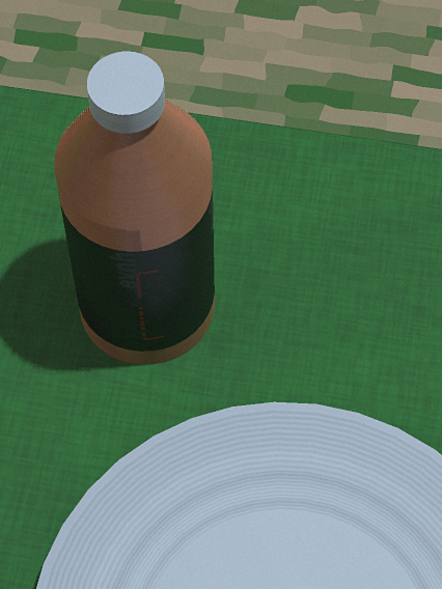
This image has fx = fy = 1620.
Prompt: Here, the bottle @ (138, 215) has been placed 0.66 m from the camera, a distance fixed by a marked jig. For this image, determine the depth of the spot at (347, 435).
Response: 0.75 m

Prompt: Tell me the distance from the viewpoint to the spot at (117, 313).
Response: 0.73 m

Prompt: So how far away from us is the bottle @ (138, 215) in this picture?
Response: 0.66 m

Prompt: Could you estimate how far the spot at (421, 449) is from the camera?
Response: 0.74 m

